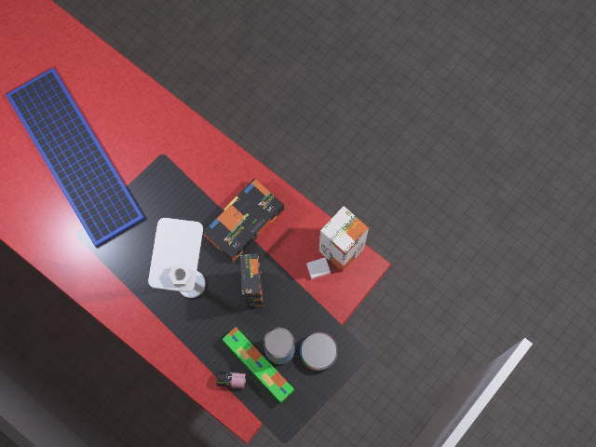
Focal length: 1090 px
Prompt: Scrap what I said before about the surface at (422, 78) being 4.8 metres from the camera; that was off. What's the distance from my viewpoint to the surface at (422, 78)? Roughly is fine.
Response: ~3.6 metres

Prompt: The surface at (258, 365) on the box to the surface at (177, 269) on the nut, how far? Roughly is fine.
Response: ~0.4 metres

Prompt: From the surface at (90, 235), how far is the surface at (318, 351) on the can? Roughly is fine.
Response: ~0.6 metres

